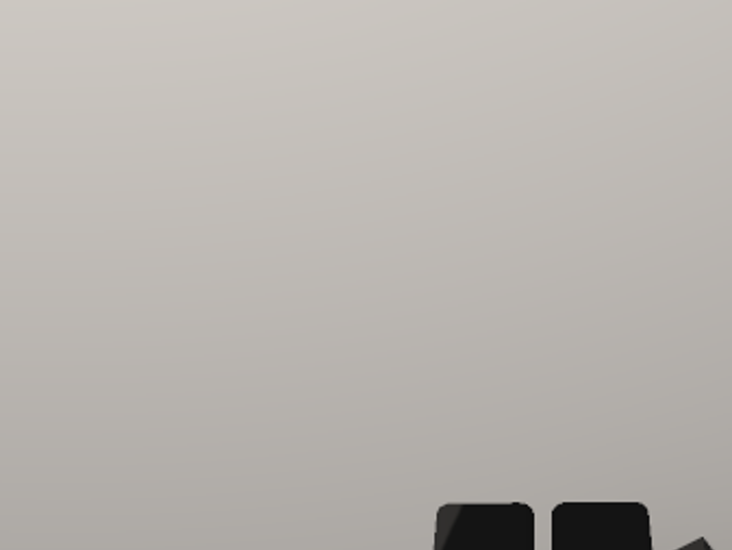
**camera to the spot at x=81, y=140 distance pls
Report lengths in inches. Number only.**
12.7

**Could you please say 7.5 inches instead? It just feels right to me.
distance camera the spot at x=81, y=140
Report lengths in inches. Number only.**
12.7

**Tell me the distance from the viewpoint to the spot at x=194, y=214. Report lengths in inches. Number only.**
13

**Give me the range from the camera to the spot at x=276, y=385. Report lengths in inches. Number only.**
13.8

